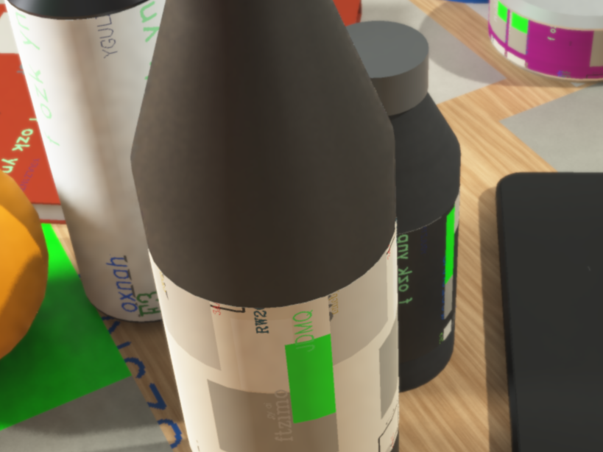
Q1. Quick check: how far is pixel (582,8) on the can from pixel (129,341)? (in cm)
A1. 24.5

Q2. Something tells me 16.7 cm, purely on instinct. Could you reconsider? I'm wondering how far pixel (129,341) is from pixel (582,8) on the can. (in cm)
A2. 24.5

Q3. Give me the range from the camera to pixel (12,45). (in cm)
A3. 53.3

